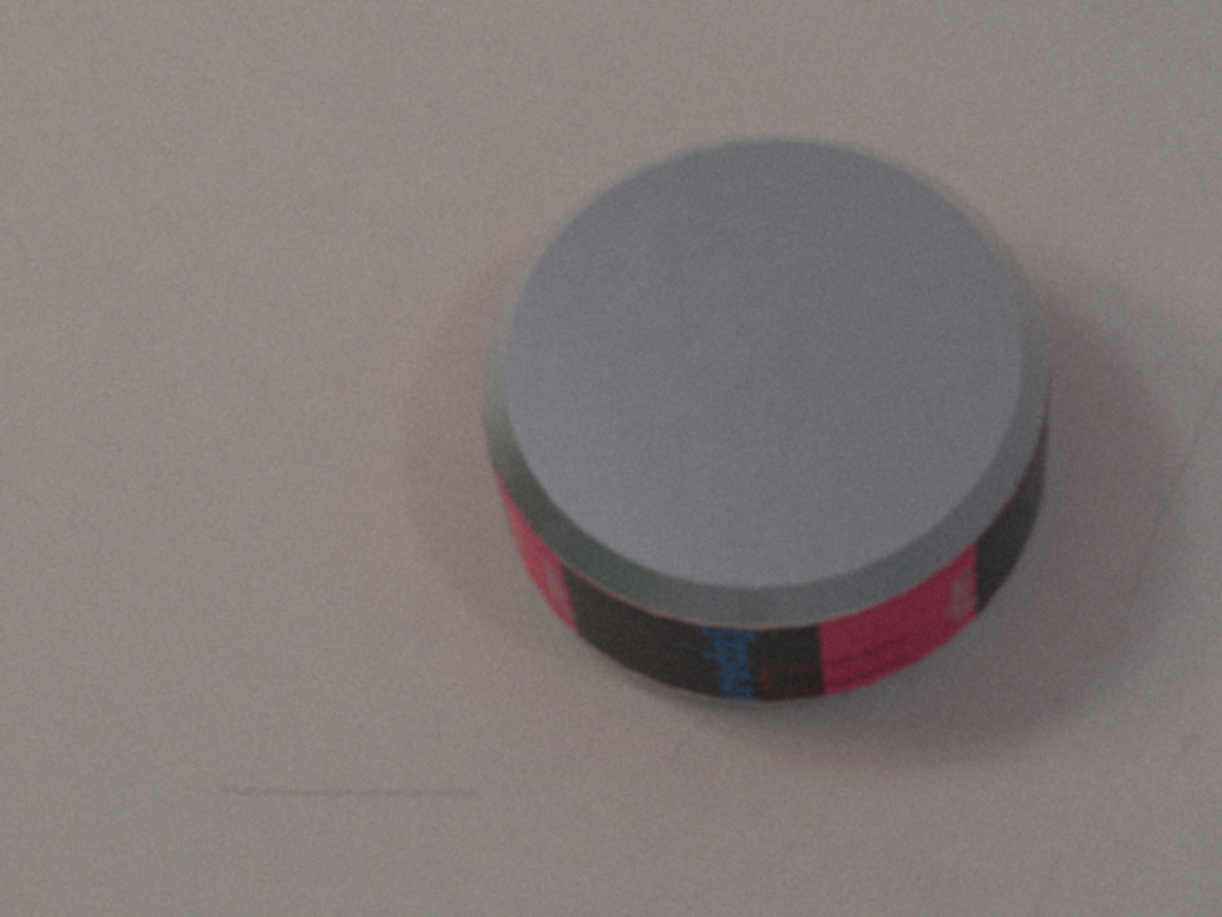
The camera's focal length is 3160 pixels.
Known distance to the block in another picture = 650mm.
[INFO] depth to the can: 464mm
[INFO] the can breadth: 83mm
